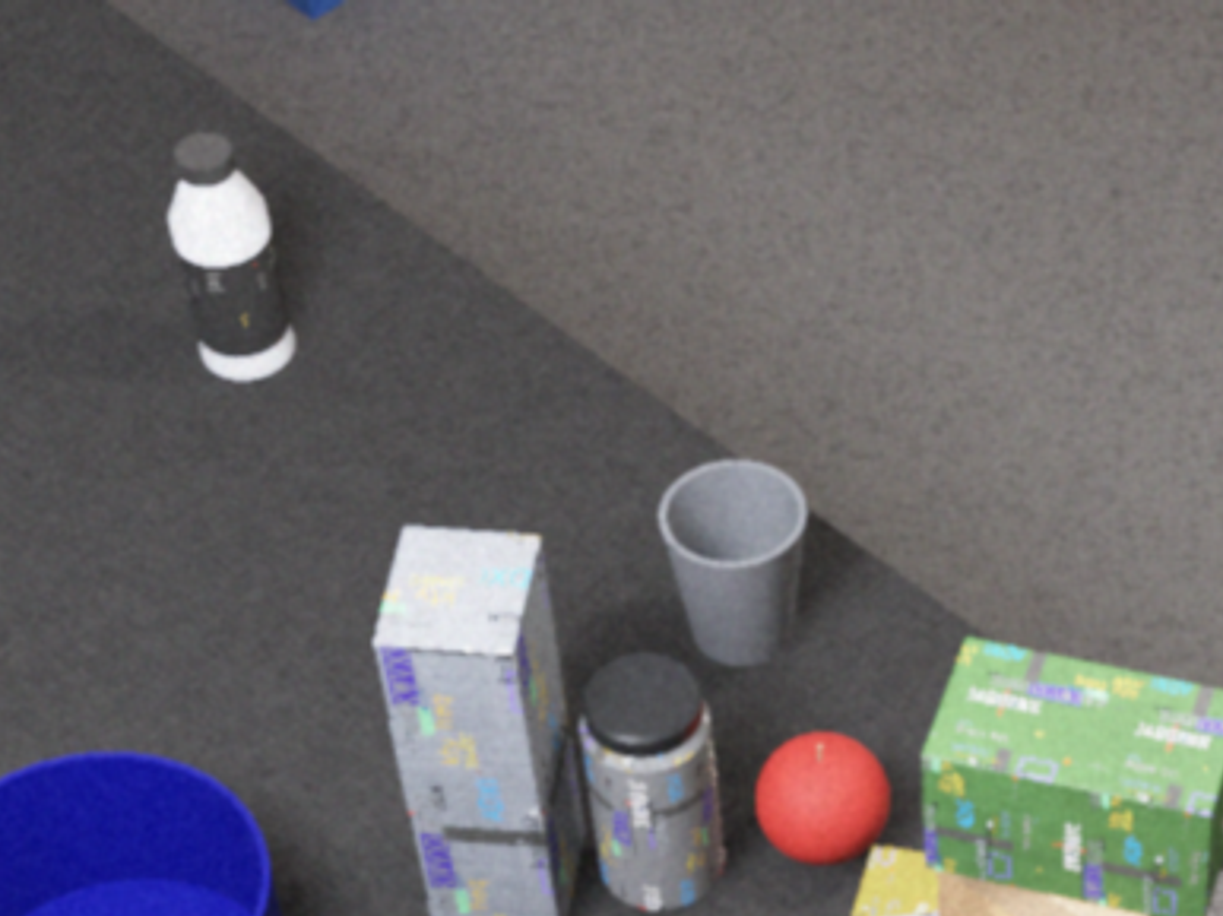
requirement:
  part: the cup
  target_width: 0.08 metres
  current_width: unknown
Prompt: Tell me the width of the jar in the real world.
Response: 0.06 metres

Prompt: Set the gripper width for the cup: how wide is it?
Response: 0.06 metres

